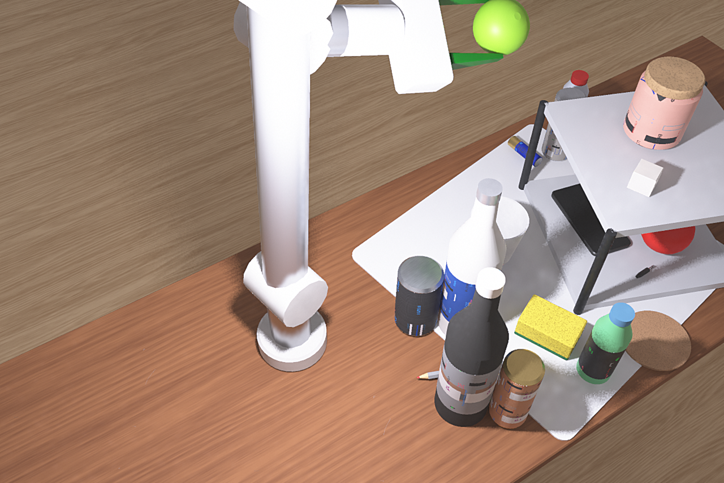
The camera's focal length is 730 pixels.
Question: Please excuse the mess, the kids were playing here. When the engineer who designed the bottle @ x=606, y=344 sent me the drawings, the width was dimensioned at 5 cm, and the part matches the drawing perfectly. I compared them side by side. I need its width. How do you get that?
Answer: True size ≈ 5.0 cm (your figure)
No estimate is needed, so the answer is 5.0 cm.
